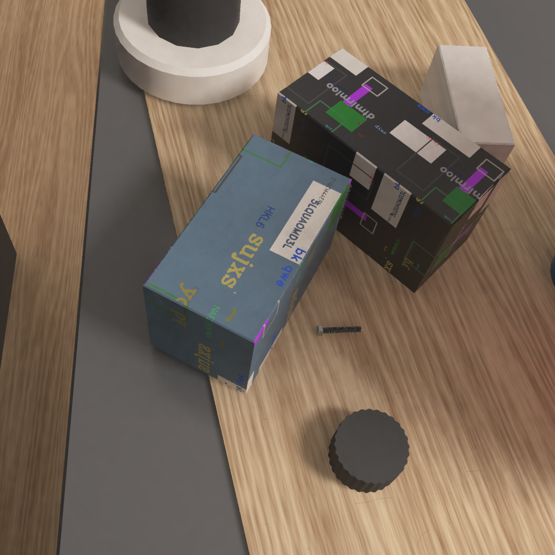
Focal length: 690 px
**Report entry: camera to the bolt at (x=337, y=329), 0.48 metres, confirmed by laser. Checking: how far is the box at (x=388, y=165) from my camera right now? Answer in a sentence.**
It's 0.45 metres away.

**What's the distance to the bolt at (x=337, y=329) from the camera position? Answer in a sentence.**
The camera is 0.48 metres from the bolt at (x=337, y=329).

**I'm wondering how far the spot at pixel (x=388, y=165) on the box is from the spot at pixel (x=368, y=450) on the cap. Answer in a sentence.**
I get 0.183 metres.

